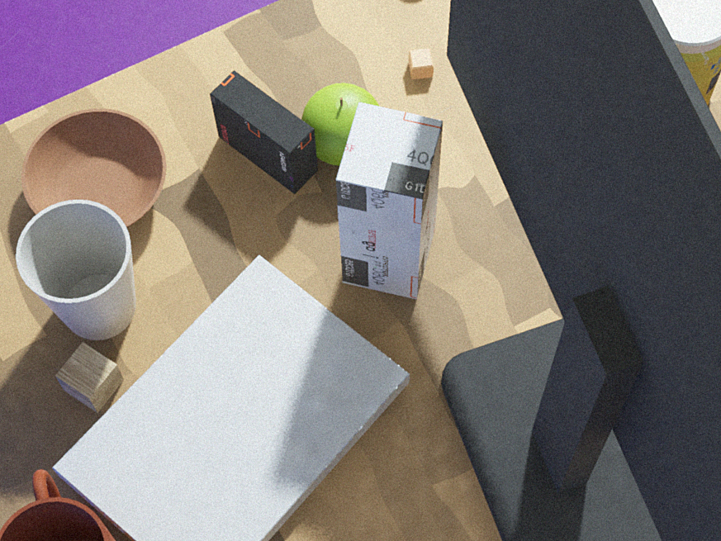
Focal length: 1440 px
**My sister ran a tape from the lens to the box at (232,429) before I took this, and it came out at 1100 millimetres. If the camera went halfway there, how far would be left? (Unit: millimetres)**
That comes to 550 millimetres.

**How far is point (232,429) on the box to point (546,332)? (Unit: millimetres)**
259 millimetres

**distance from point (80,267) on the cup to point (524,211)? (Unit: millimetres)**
I get 369 millimetres.

